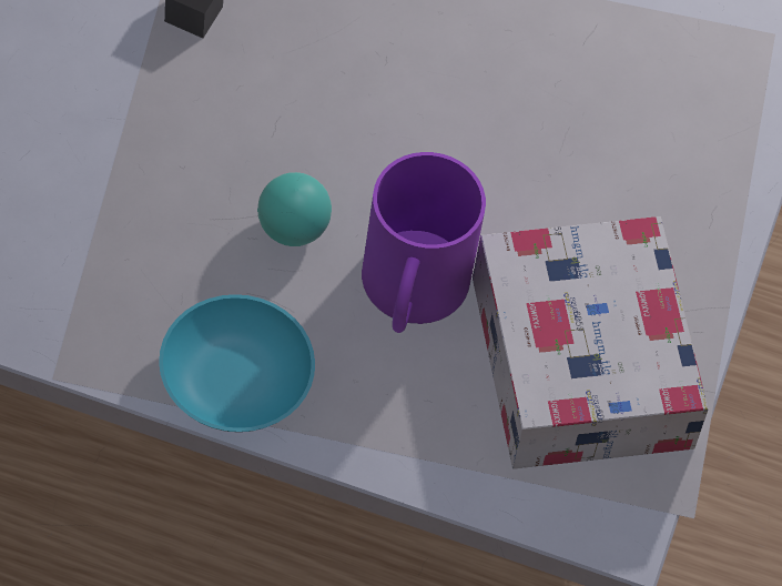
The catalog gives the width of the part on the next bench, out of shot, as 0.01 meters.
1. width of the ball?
The ball: about 0.05 meters.
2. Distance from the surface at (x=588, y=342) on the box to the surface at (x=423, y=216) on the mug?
My estimate is 0.18 meters.
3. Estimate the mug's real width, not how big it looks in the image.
0.08 meters or so.
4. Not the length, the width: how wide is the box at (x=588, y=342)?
Around 0.15 meters across.
